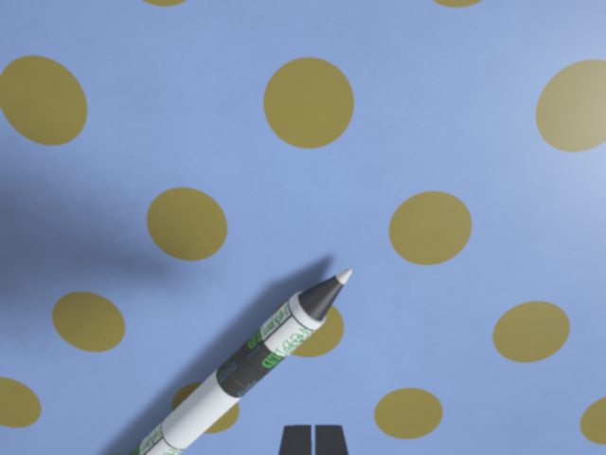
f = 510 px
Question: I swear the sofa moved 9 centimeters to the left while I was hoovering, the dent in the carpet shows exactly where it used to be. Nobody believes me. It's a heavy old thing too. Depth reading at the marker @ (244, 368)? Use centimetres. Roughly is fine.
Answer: 15

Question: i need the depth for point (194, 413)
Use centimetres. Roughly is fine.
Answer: 16

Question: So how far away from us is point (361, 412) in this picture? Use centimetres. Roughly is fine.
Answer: 17

